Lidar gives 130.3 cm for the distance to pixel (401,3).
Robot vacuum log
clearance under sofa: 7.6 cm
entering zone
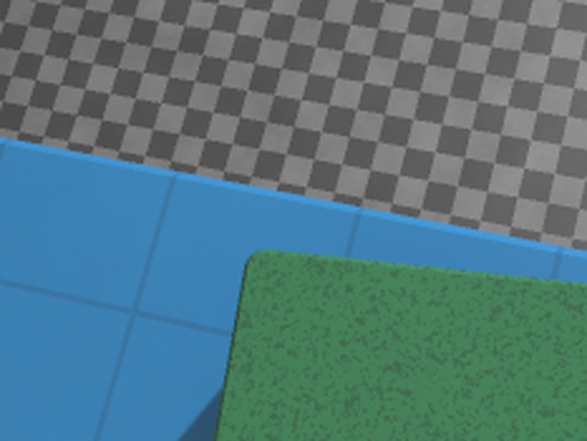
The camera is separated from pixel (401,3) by 130.3 cm.
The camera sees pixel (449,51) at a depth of 127.1 cm.
